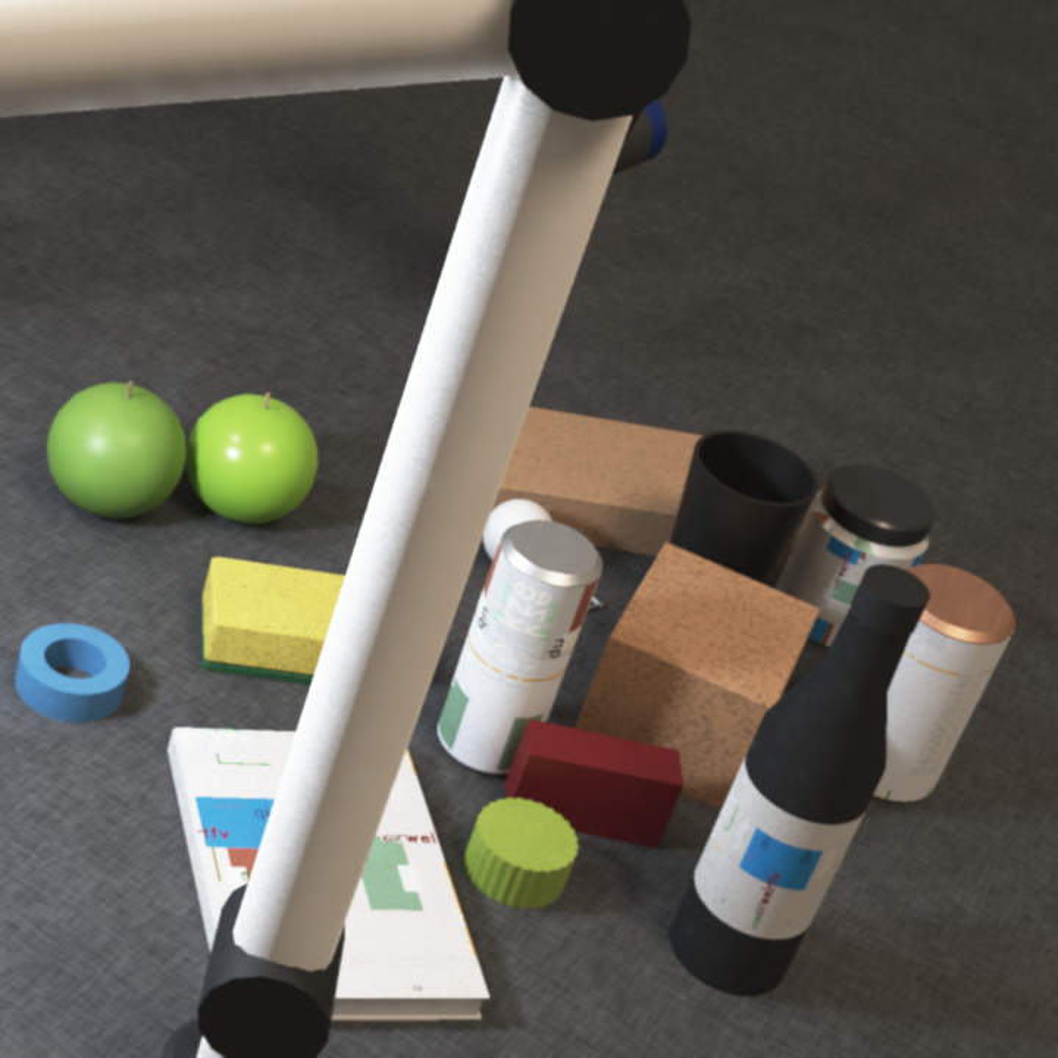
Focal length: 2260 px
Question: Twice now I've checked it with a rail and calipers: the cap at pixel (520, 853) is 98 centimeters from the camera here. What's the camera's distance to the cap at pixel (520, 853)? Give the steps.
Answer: Depth ≈ 98.0 cm (from the question)
Answer: 98.0 cm
